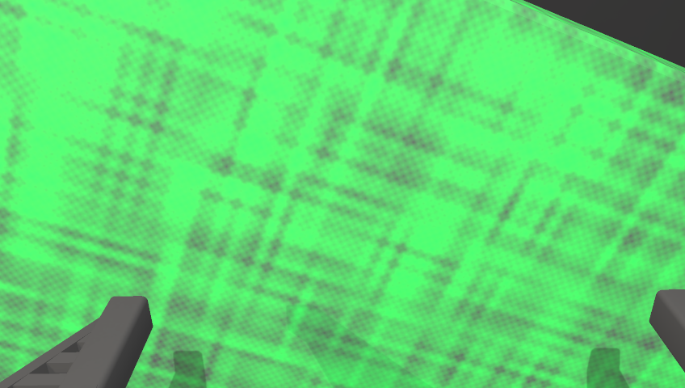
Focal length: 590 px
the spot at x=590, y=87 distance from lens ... 14 centimeters
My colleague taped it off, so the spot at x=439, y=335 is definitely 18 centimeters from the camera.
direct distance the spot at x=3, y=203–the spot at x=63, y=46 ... 5 centimeters
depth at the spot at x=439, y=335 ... 18 centimeters
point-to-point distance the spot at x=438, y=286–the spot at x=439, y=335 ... 2 centimeters
